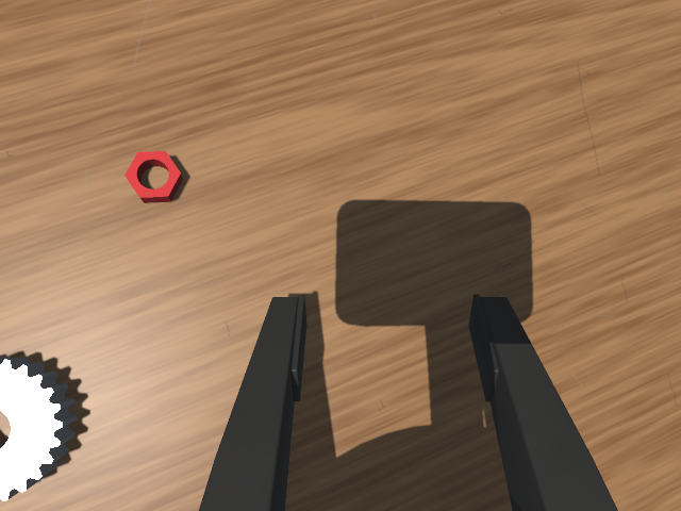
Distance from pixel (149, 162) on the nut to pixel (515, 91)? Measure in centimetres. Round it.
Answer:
12
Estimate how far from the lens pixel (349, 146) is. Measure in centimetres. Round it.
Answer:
17
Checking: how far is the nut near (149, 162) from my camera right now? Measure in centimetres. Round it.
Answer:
16
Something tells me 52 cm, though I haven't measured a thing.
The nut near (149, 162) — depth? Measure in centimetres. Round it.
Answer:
16
